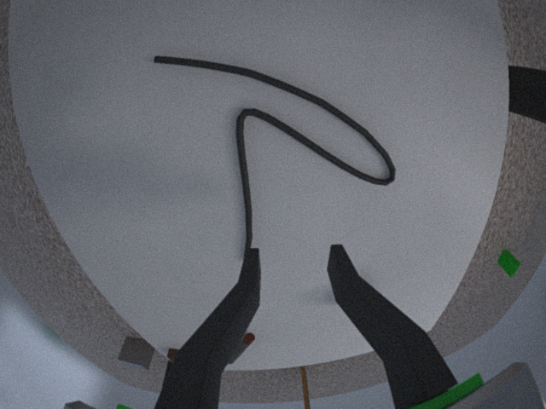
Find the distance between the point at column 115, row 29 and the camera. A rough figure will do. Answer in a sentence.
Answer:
The depth of the point at column 115, row 29 is 11 cm.
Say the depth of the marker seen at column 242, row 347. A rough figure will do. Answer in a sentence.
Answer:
The marker seen at column 242, row 347 is at a depth of 29 cm.
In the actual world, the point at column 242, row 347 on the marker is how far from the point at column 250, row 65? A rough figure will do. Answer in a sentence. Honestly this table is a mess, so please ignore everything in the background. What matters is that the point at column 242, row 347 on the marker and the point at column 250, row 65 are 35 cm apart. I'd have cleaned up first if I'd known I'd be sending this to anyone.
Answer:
Between the point at column 242, row 347 on the marker and the point at column 250, row 65, the distance is 35 cm.
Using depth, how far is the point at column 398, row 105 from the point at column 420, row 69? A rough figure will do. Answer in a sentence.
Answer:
The point at column 398, row 105 and the point at column 420, row 69 are 4 cm apart.
